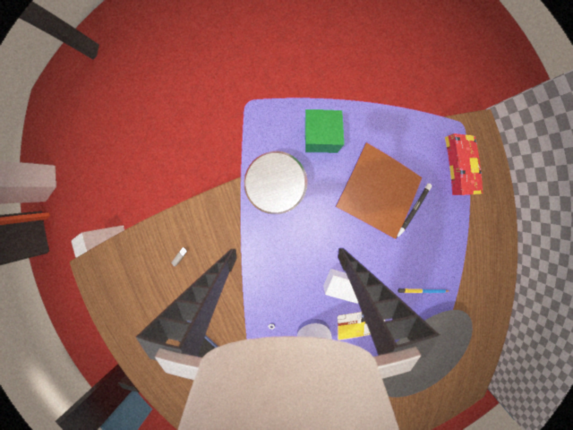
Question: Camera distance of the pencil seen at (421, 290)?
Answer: Seen from the camera, the pencil seen at (421, 290) lies at a depth of 28.9 cm.

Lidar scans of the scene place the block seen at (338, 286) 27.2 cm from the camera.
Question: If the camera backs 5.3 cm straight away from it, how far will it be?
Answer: That comes to 32.5 cm.

